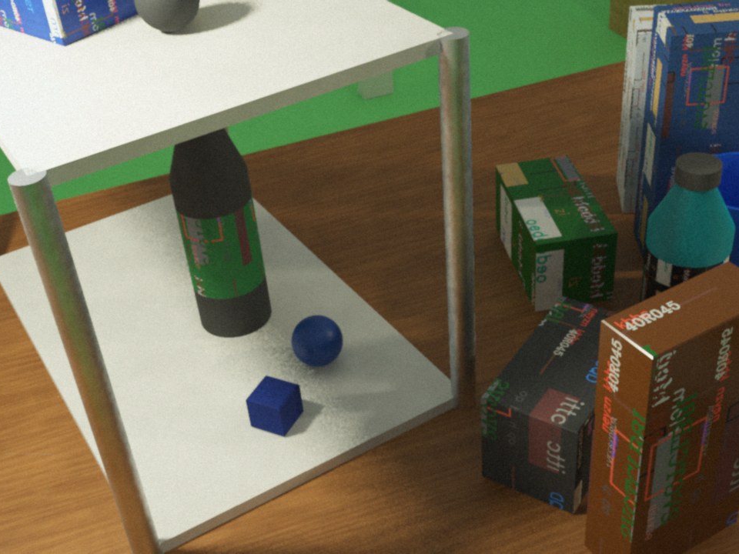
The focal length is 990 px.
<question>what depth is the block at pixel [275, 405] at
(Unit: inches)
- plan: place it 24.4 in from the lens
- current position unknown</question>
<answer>27.4</answer>
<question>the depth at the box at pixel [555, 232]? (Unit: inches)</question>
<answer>31.2</answer>
